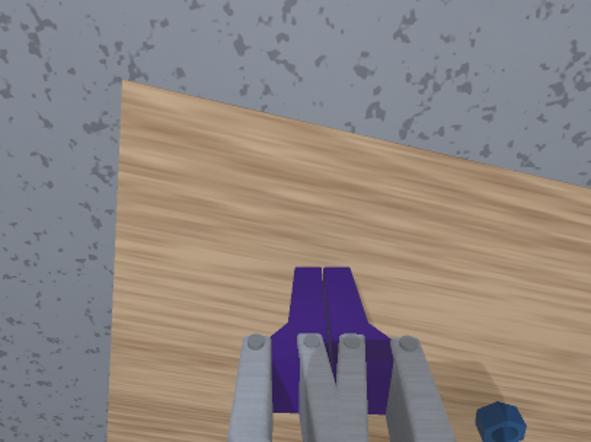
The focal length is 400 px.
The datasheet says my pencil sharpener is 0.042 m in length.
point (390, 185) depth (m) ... 0.142
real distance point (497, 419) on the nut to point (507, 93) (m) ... 0.156
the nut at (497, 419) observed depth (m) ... 0.201
